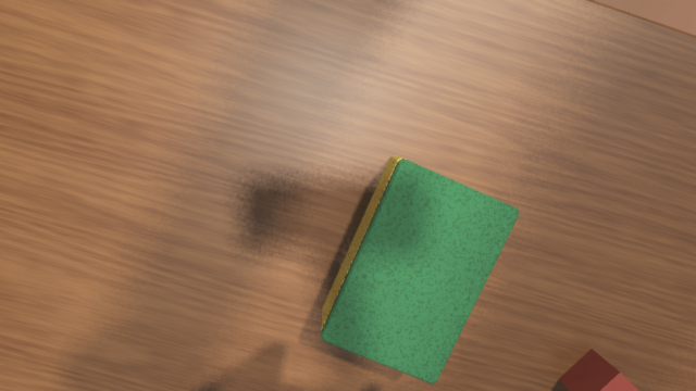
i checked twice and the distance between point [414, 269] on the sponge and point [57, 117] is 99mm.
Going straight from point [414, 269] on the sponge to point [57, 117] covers 99mm.
